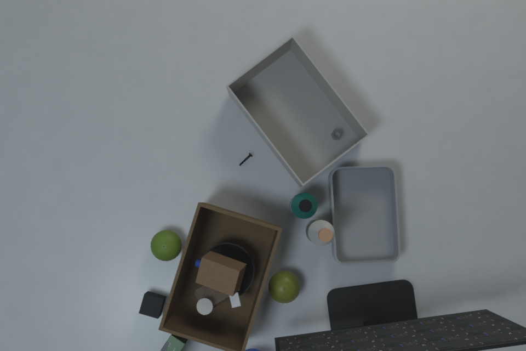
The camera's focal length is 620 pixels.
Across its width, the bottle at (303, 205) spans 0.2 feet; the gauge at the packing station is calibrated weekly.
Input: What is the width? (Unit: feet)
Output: 0.2 feet
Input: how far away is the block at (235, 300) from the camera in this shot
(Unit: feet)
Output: 4.5 feet from the camera.
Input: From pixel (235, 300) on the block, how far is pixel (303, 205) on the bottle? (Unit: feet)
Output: It comes to 0.8 feet.
